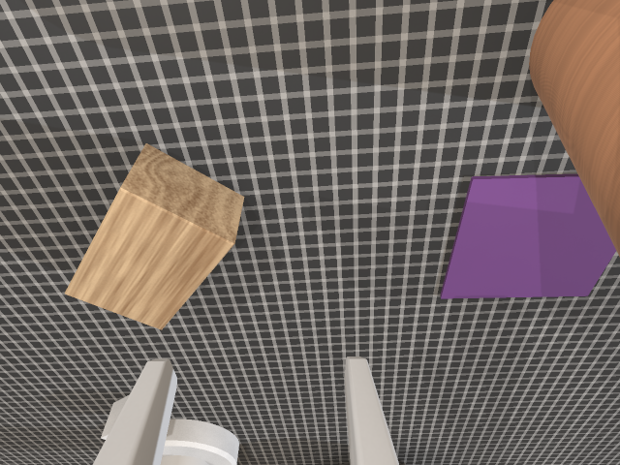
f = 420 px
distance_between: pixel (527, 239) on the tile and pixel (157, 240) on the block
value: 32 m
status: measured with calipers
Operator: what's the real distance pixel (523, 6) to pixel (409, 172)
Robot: approximately 0.071 m
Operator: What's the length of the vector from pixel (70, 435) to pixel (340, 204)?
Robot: approximately 0.341 m
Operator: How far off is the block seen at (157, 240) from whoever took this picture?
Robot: approximately 0.166 m
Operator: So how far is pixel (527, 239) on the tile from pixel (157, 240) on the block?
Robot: That 32 m doesn't fit this picture. I'd estimate 0.171 m.
